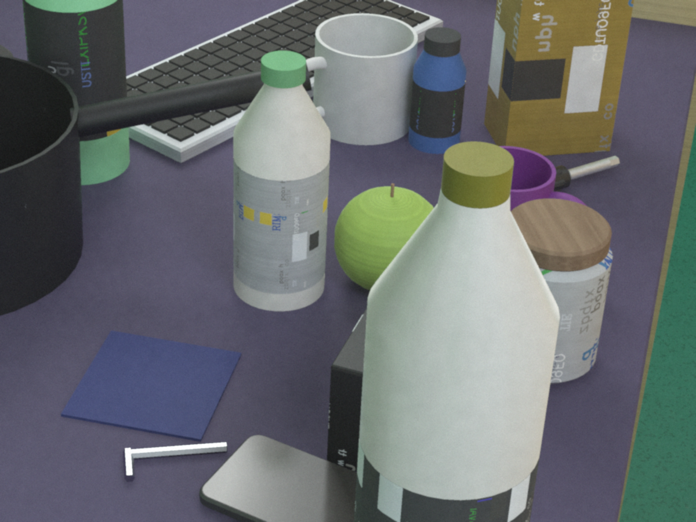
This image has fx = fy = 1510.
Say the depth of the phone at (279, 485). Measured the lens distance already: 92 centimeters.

92 centimeters

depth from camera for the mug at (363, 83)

125.9 centimeters

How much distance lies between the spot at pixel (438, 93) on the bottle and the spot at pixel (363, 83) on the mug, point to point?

6.3 centimeters

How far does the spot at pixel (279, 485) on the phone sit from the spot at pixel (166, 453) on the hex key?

7.8 centimeters

